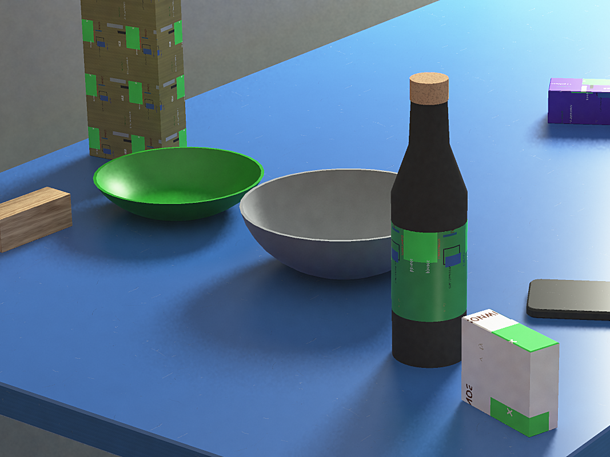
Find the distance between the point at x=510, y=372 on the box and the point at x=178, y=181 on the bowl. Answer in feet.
2
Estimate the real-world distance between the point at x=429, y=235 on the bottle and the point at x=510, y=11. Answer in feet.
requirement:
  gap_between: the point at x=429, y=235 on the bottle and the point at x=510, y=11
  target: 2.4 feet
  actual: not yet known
3.5
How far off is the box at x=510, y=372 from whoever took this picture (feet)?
5.3
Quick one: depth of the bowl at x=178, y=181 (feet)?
7
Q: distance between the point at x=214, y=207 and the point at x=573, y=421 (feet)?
1.7
